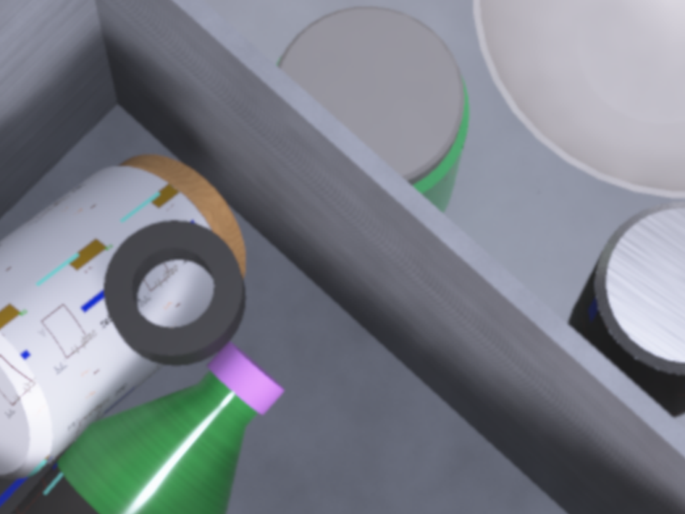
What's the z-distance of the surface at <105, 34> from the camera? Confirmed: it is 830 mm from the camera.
830 mm
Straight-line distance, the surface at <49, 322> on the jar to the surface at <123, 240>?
49 mm
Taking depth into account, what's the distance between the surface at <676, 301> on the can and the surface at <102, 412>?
210 mm
